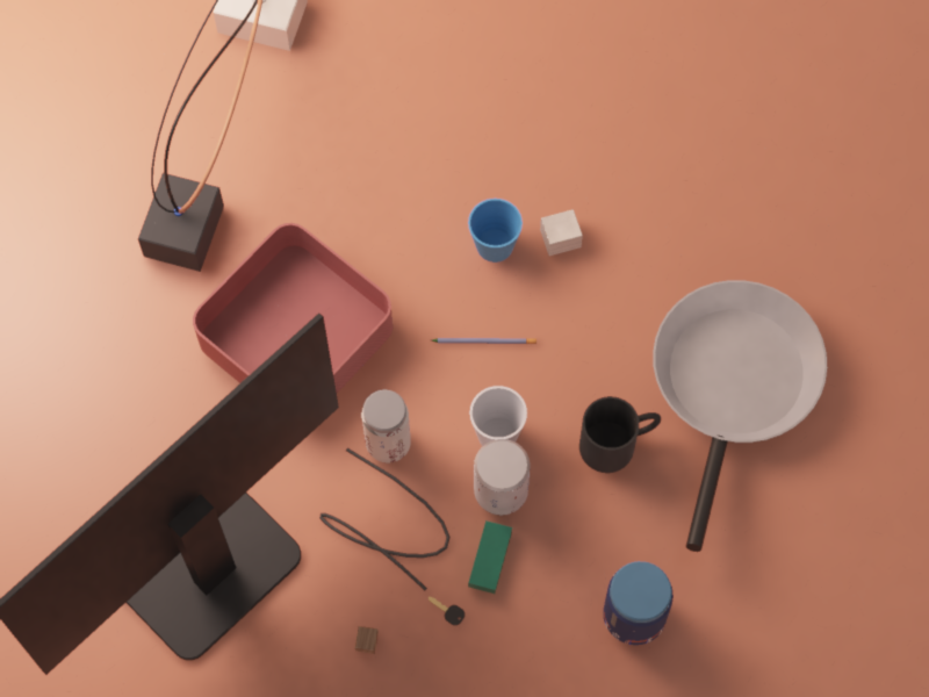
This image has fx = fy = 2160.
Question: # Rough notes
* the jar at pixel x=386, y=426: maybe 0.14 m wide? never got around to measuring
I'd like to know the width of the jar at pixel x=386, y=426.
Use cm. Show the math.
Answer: Depth ≈ 286.3 cm
Edge pixels: (364, 428), (409, 424)
Size in the image = √((409 − 364)² + (428 − 424)²) = 45 px
Physical size = depth × size in the image / focal length = 286.3 × 45 / 2160 = 6.0 cm
